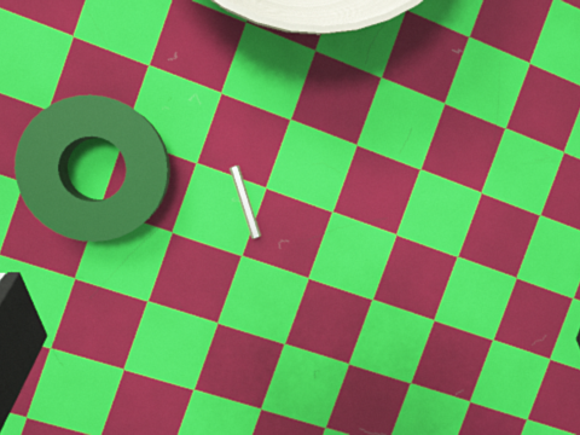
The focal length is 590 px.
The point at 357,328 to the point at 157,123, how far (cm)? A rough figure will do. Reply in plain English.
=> Straight-line distance, the point at 357,328 to the point at 157,123: 16 cm.
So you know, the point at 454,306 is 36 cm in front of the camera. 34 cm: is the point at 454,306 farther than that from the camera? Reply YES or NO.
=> YES.
